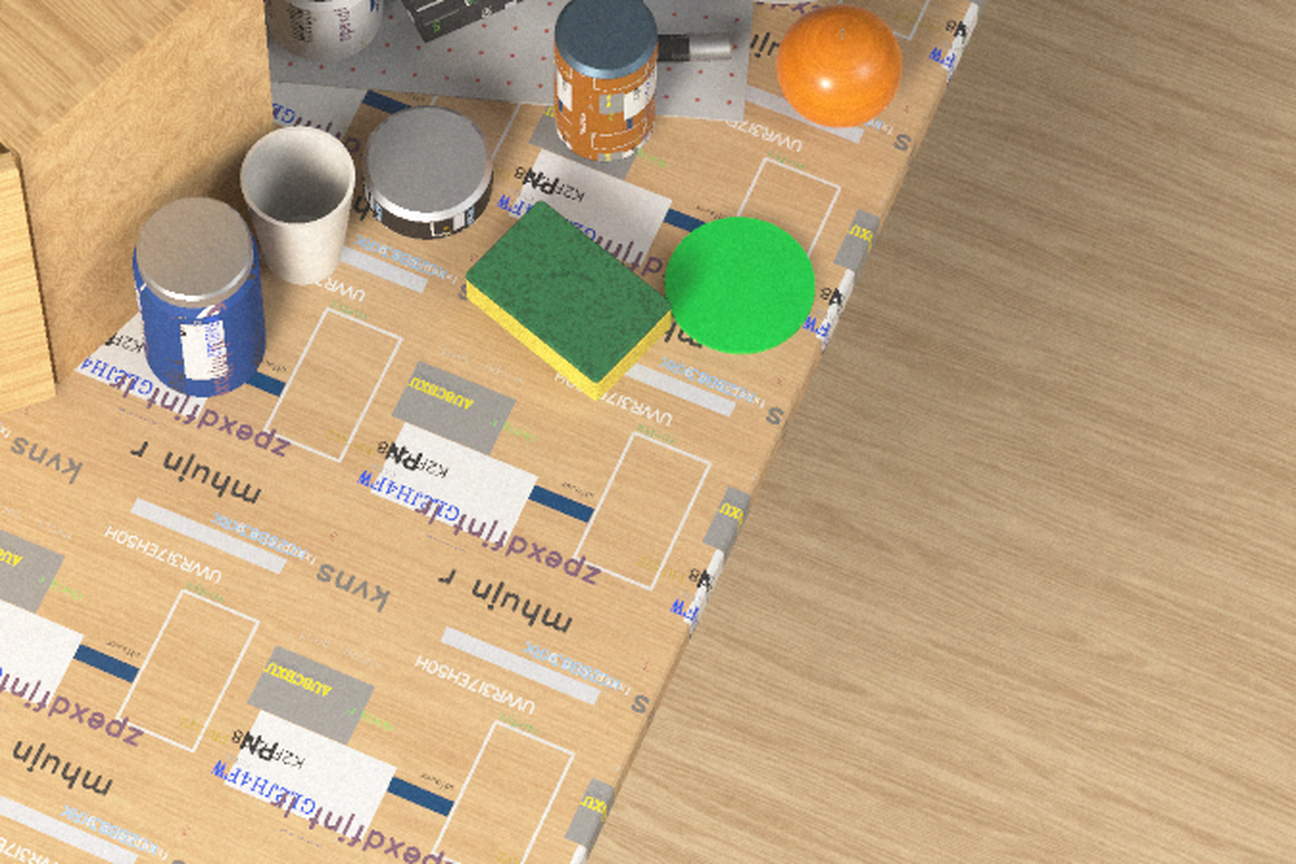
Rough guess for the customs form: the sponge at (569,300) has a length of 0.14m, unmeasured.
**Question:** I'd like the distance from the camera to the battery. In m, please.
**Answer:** 3.83m

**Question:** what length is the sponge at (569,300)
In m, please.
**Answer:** 0.12m

